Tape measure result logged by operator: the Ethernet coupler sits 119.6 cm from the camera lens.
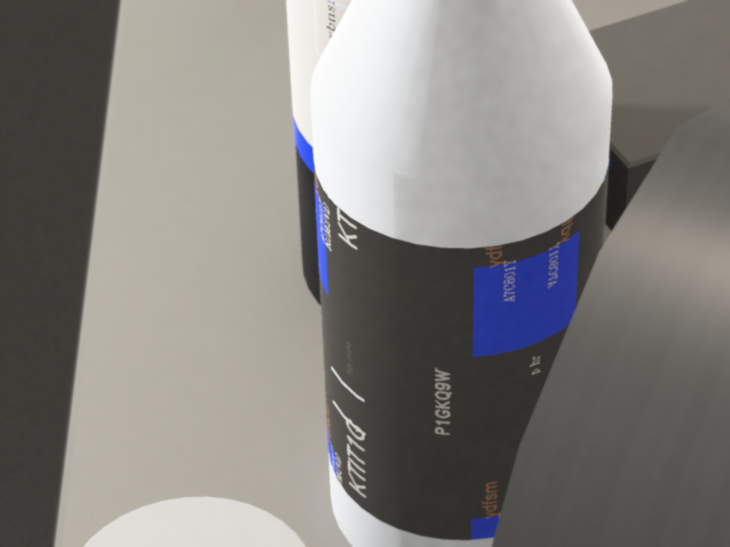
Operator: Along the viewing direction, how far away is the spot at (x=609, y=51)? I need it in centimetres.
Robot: 55.9 cm
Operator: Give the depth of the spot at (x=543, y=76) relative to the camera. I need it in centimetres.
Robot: 39.2 cm
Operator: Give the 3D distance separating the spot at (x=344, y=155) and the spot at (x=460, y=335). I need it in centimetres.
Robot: 4.2 cm
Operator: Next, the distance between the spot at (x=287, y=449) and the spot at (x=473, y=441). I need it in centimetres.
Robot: 7.1 cm
